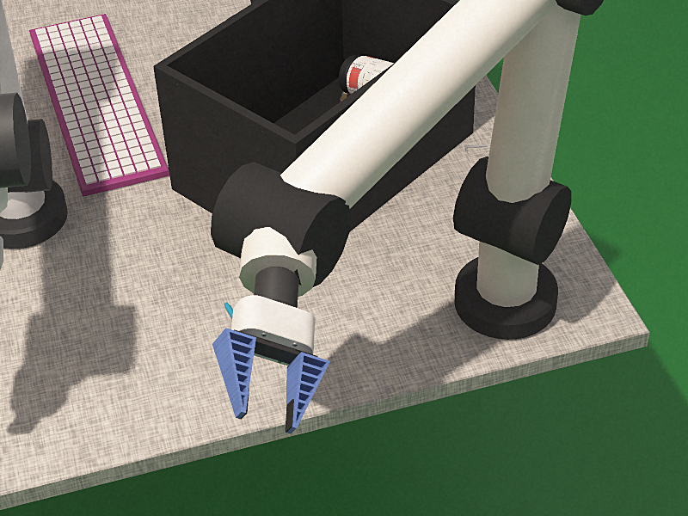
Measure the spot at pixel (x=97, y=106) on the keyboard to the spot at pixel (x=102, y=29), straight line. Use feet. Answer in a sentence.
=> A string stretched from the spot at pixel (x=97, y=106) on the keyboard to the spot at pixel (x=102, y=29) would measure 0.7 ft.
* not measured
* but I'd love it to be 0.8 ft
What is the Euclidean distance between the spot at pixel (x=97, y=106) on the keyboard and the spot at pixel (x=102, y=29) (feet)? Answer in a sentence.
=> The direct distance between the spot at pixel (x=97, y=106) on the keyboard and the spot at pixel (x=102, y=29) works out to 0.7 ft.
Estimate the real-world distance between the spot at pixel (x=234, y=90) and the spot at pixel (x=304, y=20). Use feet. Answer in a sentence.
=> The distance from the spot at pixel (x=234, y=90) to the spot at pixel (x=304, y=20) is 0.5 ft.
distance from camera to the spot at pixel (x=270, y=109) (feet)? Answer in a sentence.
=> The distance from the camera to the spot at pixel (x=270, y=109) is 6.8 ft.
